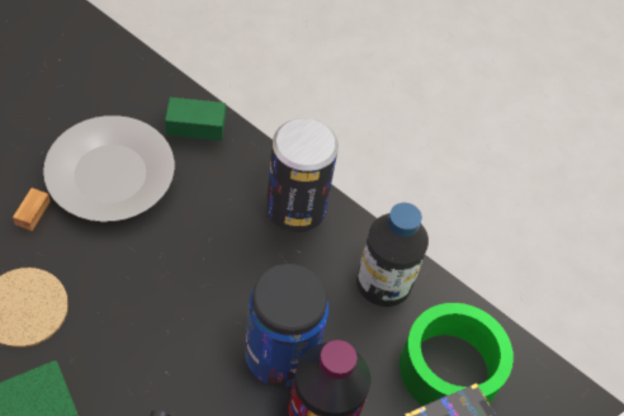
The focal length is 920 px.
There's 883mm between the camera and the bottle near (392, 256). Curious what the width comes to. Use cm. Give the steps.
Distance from the camera = 88.3 cm (your figure)
Edge pixels: (365, 244), (422, 263)
Apparent size = √((422 − 365)² + (263 − 244)²) = 60 px
Real size = distance from the camera × apparent size / focal length = 88.3 × 60 / 920 = 5.8 cm
